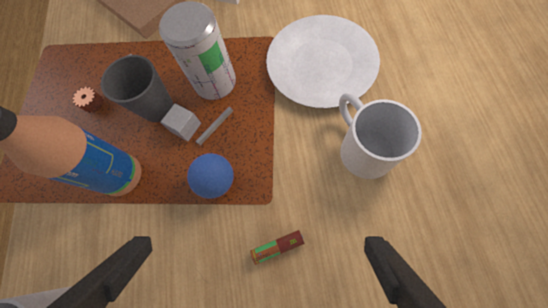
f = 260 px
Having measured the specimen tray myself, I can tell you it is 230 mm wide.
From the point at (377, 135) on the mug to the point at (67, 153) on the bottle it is 361 mm.
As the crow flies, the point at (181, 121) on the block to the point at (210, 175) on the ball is 100 mm.
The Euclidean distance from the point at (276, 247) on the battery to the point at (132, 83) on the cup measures 303 mm.
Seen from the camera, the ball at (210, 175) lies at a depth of 309 mm.
